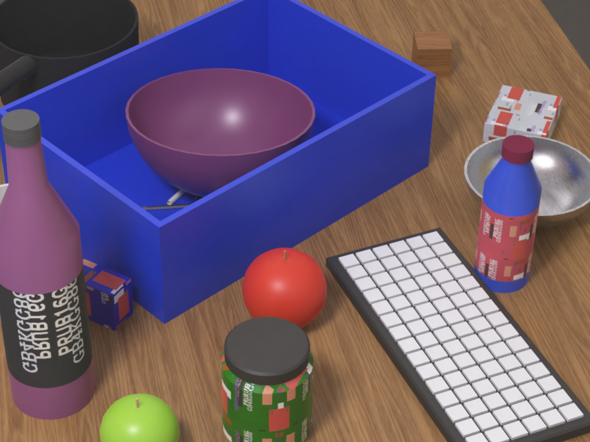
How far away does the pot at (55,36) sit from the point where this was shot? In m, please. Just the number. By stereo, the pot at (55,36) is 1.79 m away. 1.79
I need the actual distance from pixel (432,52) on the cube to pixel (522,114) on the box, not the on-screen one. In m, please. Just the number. 0.15
